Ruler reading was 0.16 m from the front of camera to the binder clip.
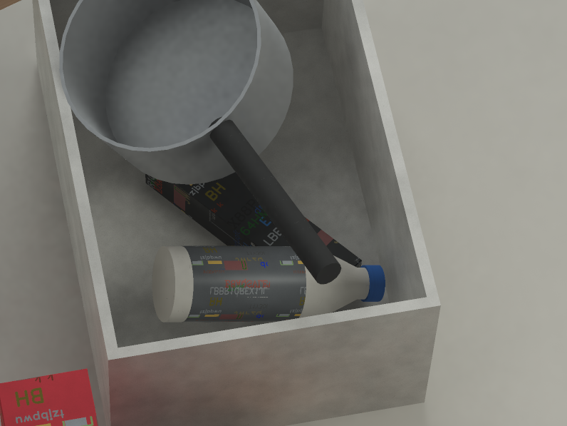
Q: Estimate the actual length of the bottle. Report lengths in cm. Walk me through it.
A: Depth ≈ 243.1 cm
Edge pixels: (152, 284), (385, 284)
Span in the image = 385 − 152 = 233 px
Focal length ≈ 3010 px
Physical span = depth × span in the image ÷ focal length = 243.1 × 233 ÷ 3010 = 18.8 cm
